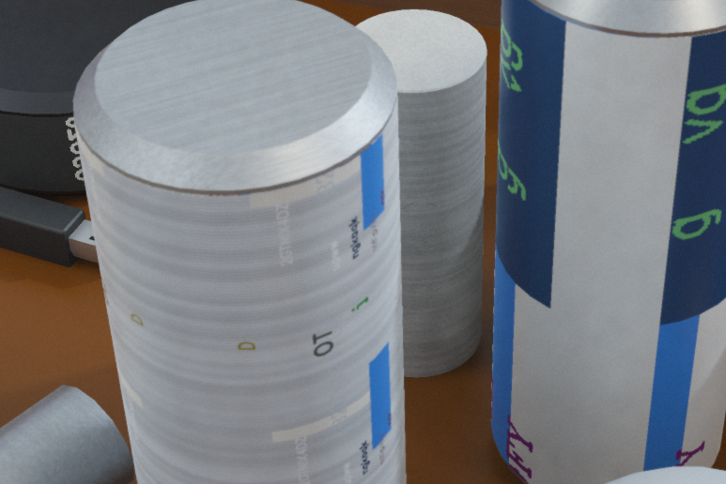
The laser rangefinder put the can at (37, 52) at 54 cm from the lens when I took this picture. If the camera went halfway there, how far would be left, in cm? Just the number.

27

